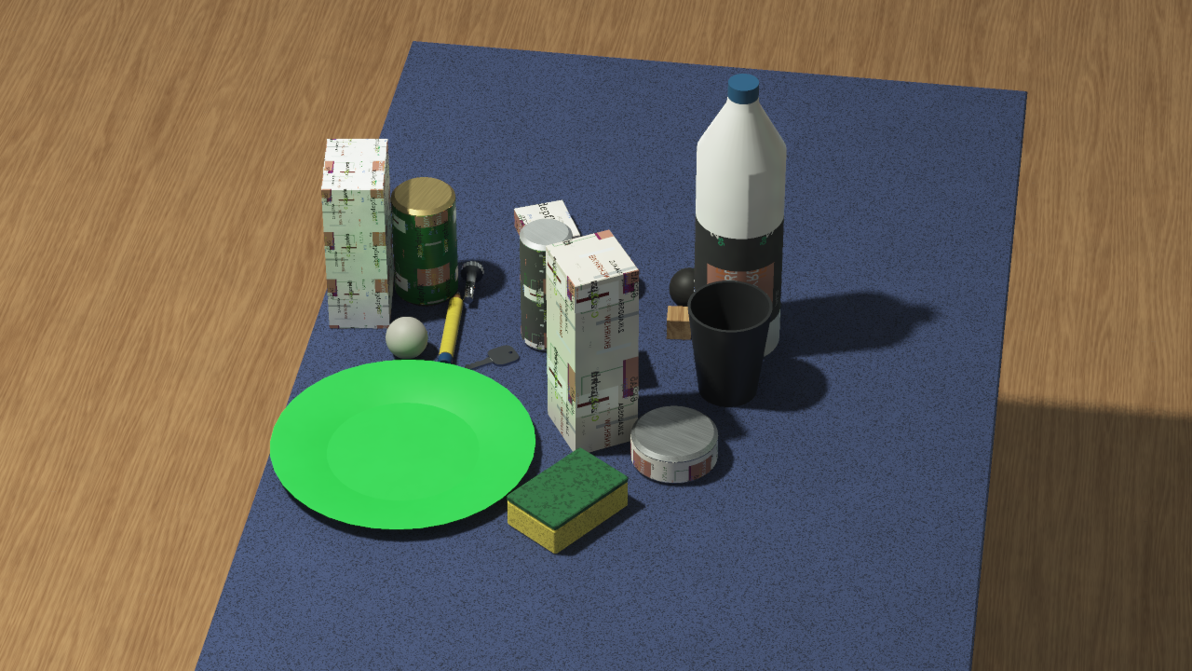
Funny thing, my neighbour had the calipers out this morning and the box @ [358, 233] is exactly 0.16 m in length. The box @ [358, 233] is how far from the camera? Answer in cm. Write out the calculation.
Real size: about 16.0 cm (as stated)
Opposite edges: (353, 139), (361, 327)
Size in pixels = sqrt((361 - 353)^2 + (327 - 139)^2) = 188 px
Focal length: about 3560 px
Distance from the camera = focal length * real size / size in pixels = 3560 * 16.0 / 188 = 303.0 cm
